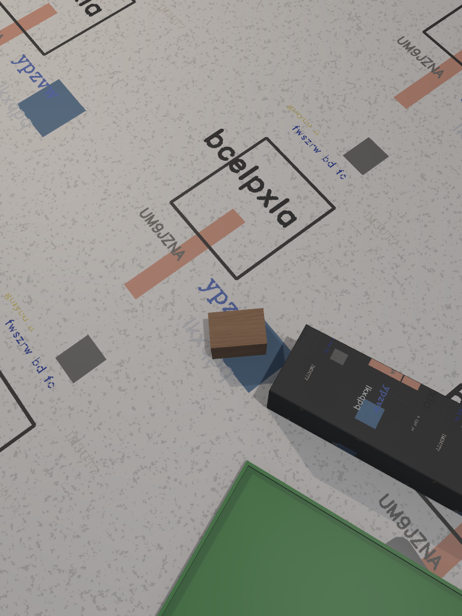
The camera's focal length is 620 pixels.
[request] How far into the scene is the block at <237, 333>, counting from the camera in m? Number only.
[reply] 0.554
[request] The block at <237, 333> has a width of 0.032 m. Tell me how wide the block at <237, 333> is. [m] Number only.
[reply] 0.032
